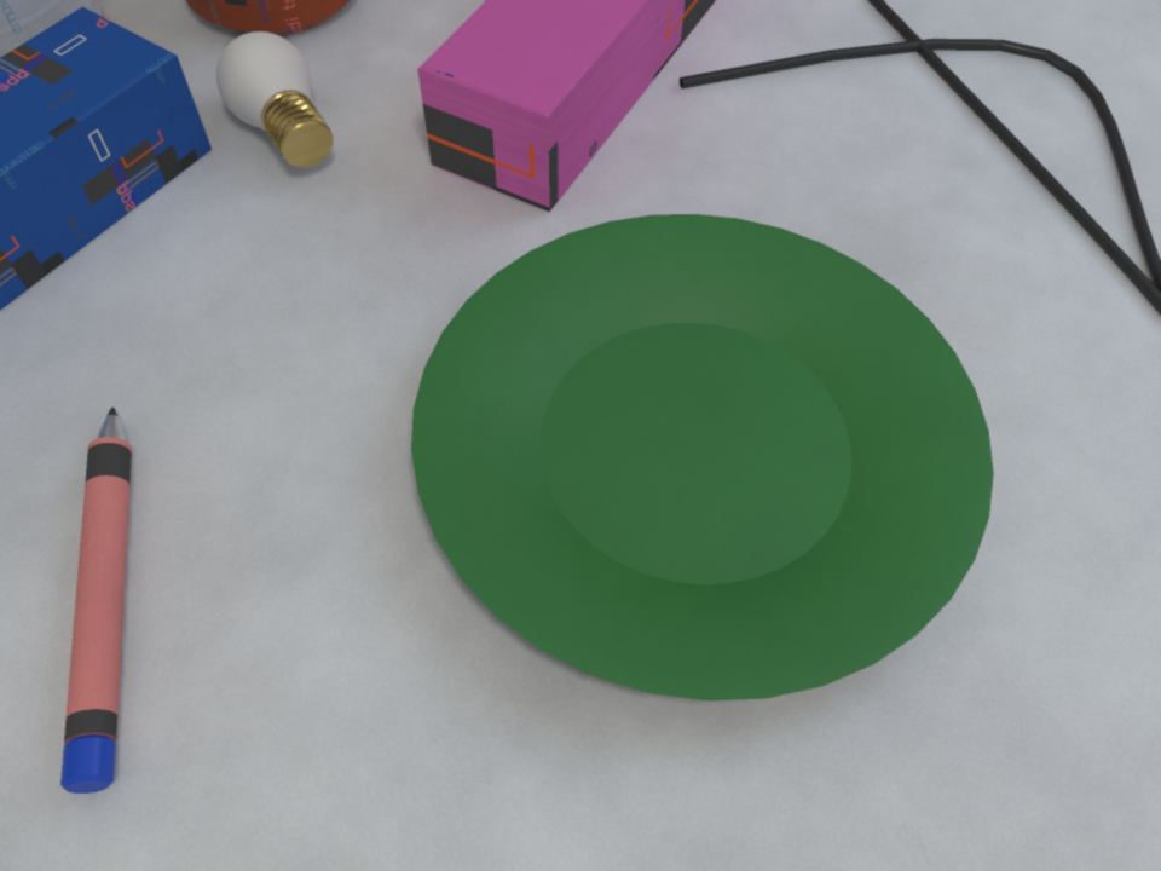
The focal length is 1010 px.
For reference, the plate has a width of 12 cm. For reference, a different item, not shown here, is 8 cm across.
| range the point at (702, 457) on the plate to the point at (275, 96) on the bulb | 15 cm |
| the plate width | 12 cm |
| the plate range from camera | 22 cm |
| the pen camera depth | 19 cm |
